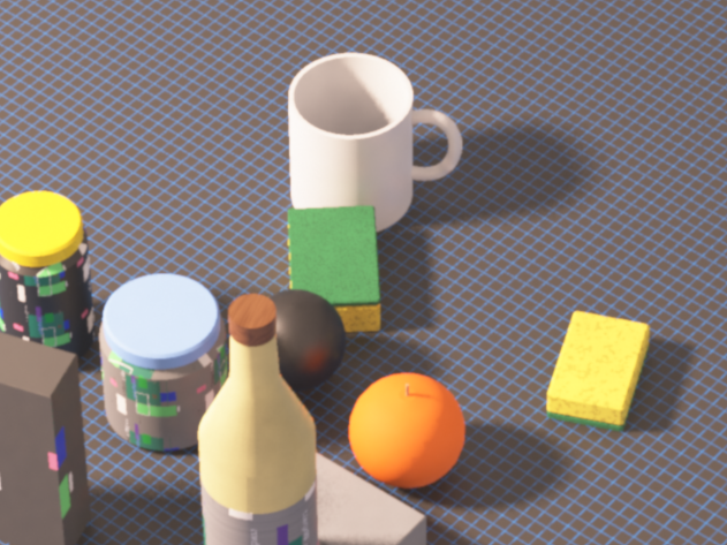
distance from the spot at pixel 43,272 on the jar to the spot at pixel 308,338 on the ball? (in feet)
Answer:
0.6 feet
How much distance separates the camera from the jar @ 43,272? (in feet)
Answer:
It's roughly 9.7 feet from the lens.
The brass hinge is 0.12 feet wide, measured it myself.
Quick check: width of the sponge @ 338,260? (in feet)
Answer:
0.2 feet, roughly.
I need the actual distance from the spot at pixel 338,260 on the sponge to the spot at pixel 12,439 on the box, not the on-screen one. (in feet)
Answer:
Estimated: 1.1 feet.
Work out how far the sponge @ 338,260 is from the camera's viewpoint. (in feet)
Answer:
It's about 10 feet away.
